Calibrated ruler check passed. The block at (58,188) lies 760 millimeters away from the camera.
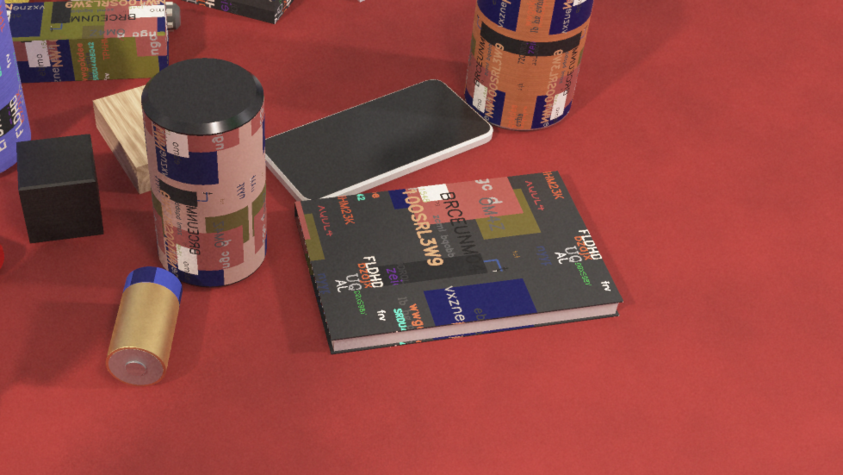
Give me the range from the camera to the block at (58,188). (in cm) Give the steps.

Depth ~ 76.0 cm (from the question)
Answer: 76.0 cm
